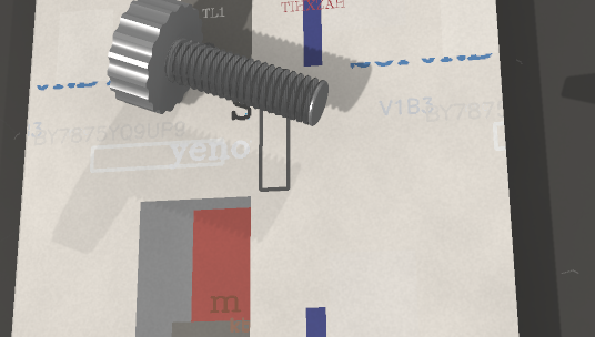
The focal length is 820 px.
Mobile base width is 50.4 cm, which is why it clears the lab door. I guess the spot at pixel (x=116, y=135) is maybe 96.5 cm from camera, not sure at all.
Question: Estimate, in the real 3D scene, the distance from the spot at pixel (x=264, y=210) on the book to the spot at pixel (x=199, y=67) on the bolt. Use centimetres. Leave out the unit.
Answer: 4

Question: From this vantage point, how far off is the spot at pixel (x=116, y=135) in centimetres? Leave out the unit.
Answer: 22.4

